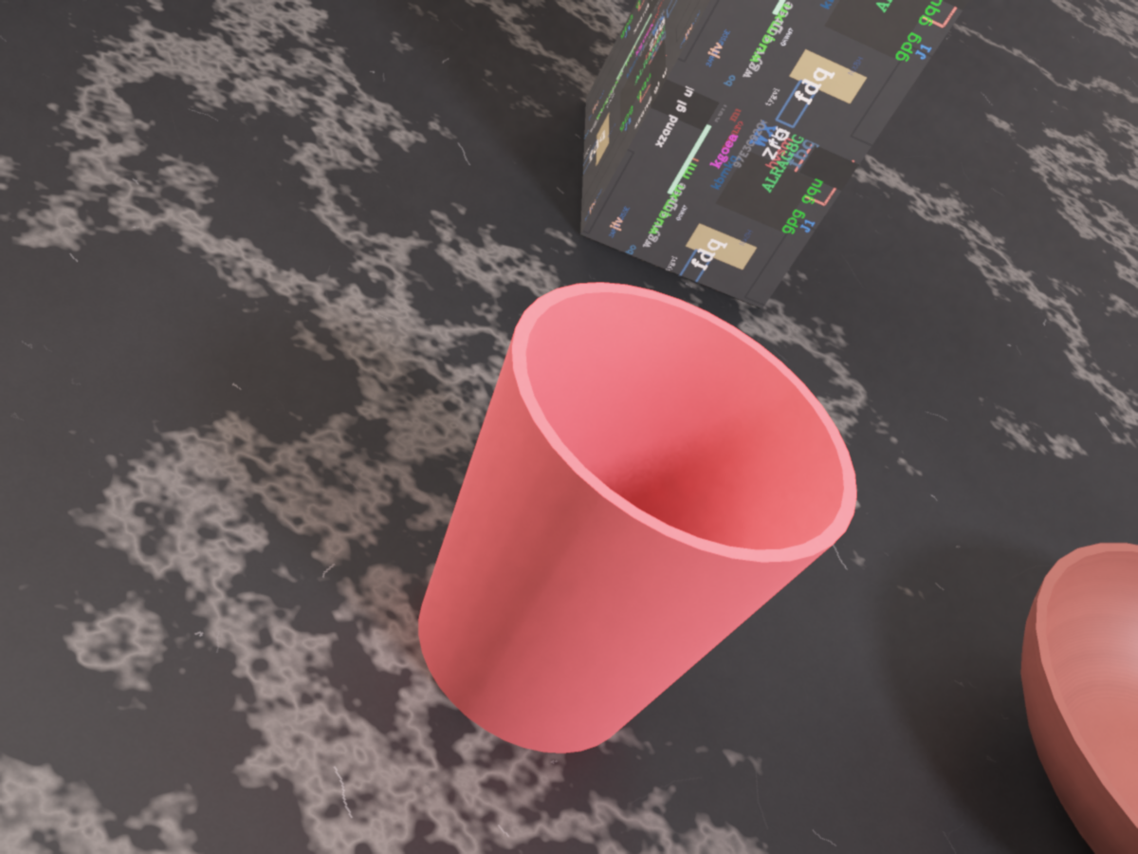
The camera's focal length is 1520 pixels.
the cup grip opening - 3 in
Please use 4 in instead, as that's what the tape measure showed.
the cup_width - 4 in
